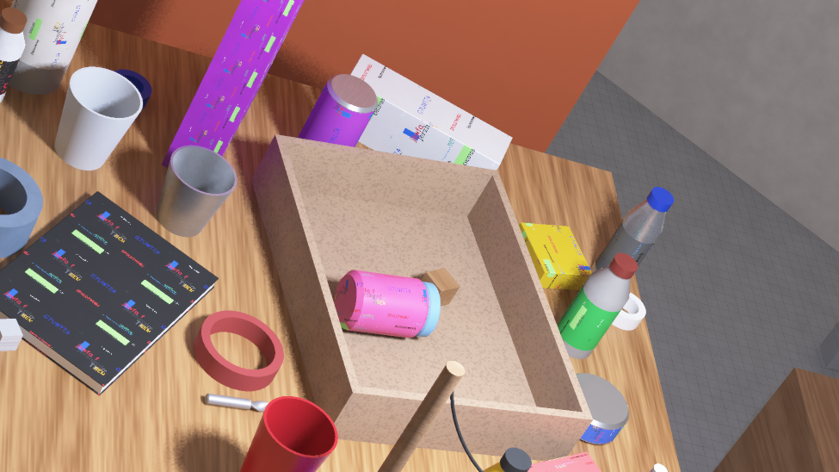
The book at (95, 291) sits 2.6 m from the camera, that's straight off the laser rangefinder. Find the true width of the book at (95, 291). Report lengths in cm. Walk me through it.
Distance ≈ 260.0 cm, as given
Edges: (32, 244), (160, 338)
Apparent span = √((160 - 32)² + (338 - 244)²) = 159 px
Focal length ≈ 2410 px
Physical span = distance × apparent span / focal length = 260.0 × 159 / 2410 = 17.2 cm
